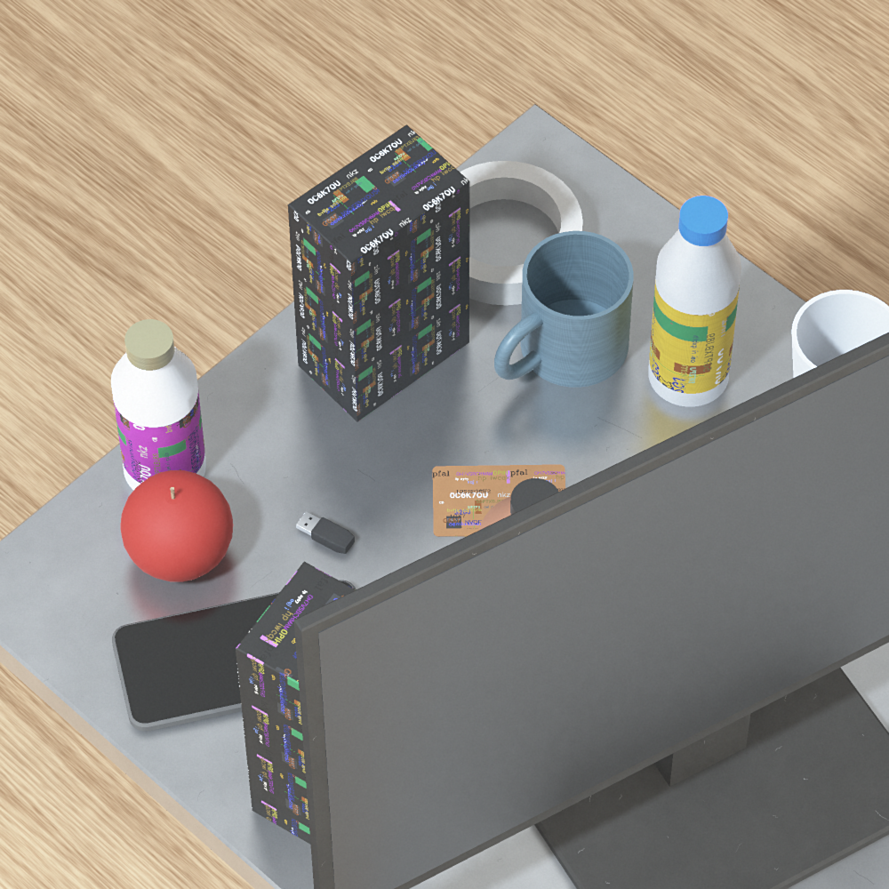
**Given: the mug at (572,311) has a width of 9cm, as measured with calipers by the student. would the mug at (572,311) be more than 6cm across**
Yes

